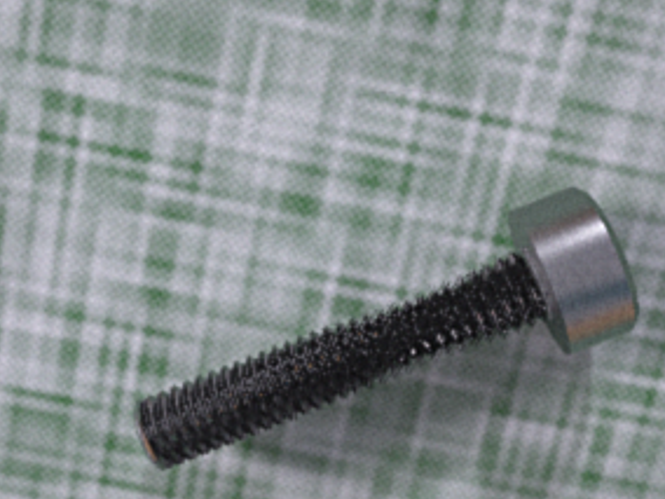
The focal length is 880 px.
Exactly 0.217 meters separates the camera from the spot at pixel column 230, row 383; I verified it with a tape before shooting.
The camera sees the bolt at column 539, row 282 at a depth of 0.208 meters.
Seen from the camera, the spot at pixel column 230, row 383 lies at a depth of 0.217 meters.
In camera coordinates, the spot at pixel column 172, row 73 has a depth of 0.227 meters.
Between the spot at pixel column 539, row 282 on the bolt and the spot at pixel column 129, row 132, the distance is 0.11 meters.
